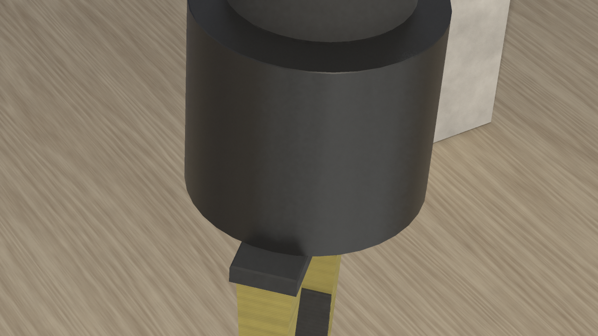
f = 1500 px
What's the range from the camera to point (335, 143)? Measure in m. About 0.38 m
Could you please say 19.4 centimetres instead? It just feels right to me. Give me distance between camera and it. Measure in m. About 0.38 m
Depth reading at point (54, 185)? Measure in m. About 2.127 m
